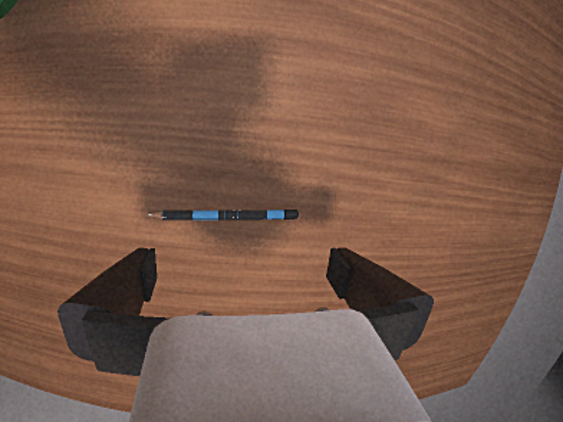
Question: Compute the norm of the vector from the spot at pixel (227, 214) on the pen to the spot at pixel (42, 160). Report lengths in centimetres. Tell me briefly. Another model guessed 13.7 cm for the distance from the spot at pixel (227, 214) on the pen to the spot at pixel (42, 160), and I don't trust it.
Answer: Around 15.5 centimeters, point to point.

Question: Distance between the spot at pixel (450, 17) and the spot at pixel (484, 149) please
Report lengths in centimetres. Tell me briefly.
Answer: Roughly 12.6 centimeters in a straight line.

